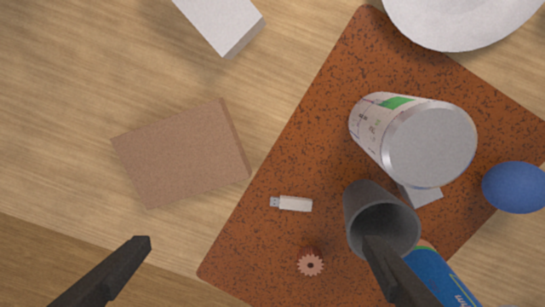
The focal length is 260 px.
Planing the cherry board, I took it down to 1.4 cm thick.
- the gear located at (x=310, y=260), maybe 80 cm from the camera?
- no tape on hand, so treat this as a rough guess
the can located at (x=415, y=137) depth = 18.4 cm
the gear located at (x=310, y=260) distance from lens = 33.6 cm
